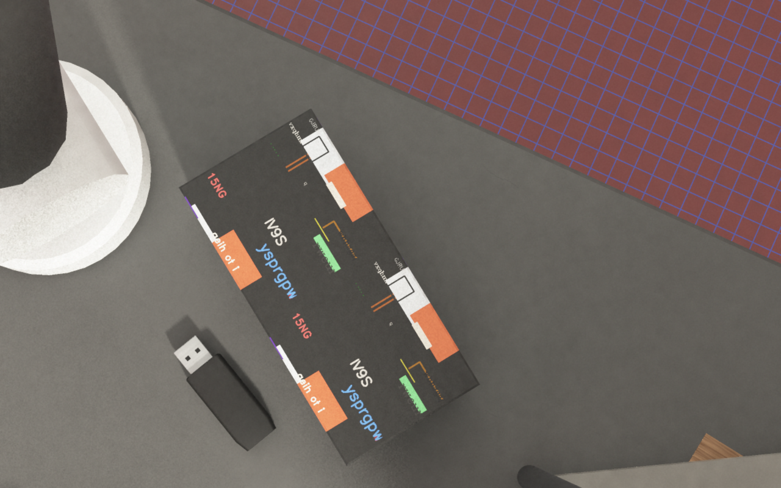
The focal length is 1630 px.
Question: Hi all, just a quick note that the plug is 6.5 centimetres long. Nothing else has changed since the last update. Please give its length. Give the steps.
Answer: True size ~ 6.5 cm (from the question)
There's nothing to calculate: the length is 6.5 cm.
